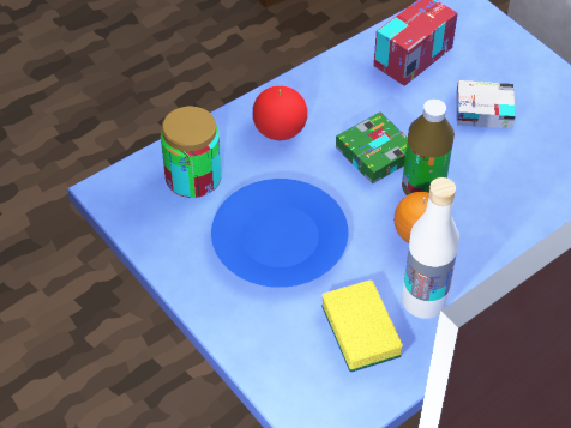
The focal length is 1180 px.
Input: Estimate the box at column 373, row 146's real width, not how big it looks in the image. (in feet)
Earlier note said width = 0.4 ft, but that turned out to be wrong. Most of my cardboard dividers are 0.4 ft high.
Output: approx. 0.3 ft
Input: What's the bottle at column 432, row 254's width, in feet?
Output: approx. 0.2 ft
